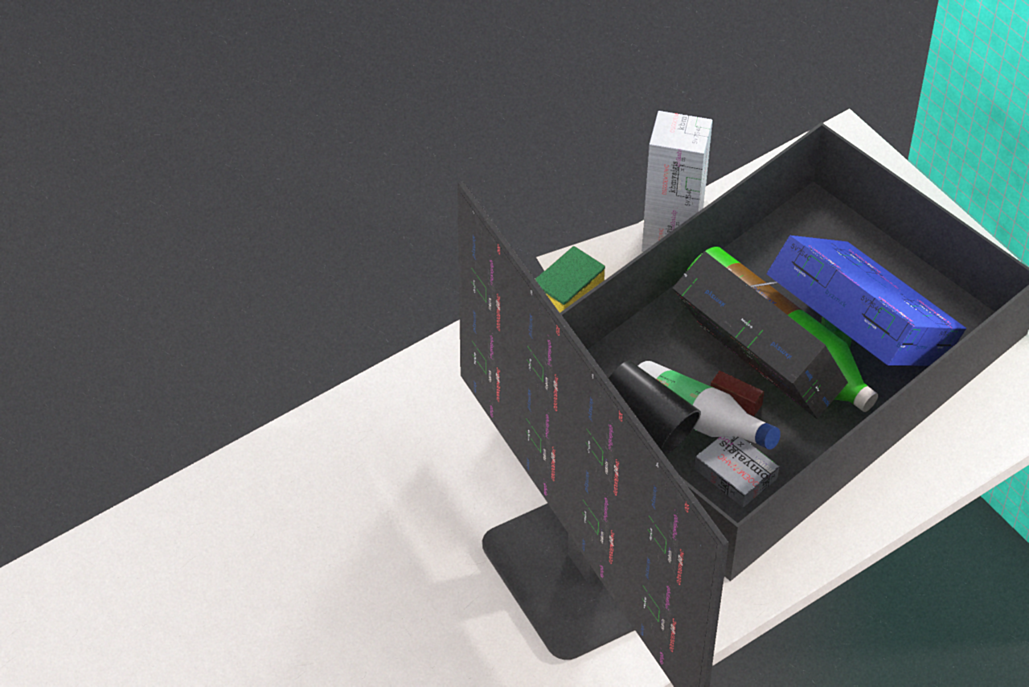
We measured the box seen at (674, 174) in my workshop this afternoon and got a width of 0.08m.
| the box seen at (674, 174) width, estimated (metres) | 0.08 |
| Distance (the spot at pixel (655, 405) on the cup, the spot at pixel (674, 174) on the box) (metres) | 0.37 |
